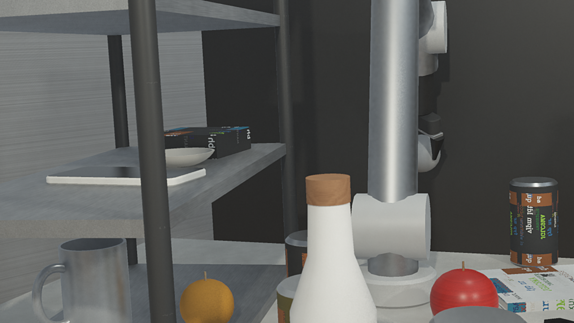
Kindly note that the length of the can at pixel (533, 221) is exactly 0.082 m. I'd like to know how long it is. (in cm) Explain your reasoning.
Actual size = 8.2 cm (your figure)
There's nothing to calculate: the length is 8.2 cm.
